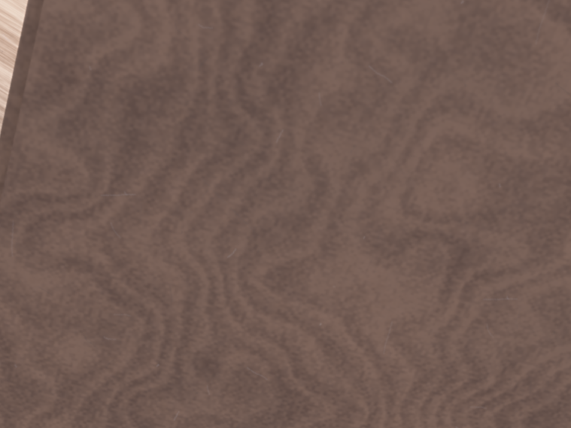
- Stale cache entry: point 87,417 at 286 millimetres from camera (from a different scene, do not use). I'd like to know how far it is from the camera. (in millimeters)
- 347 millimetres.
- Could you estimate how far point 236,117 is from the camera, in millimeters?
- 288 millimetres.
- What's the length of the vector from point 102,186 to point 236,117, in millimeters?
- 36 millimetres.
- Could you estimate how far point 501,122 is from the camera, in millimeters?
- 285 millimetres.
